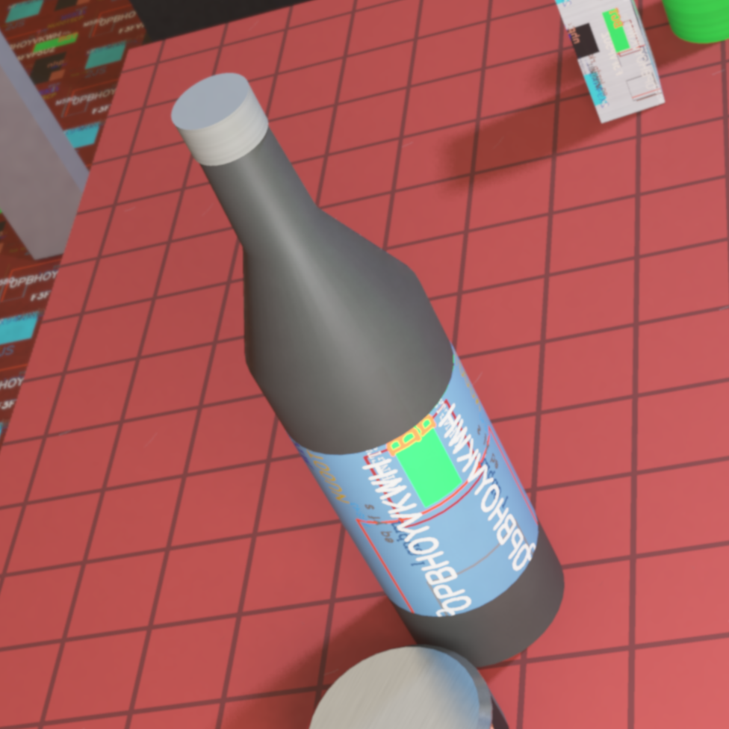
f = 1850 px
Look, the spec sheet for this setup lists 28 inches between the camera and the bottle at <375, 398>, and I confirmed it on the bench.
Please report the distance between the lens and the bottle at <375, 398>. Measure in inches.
28 inches.
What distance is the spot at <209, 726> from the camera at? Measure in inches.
About 34 inches.
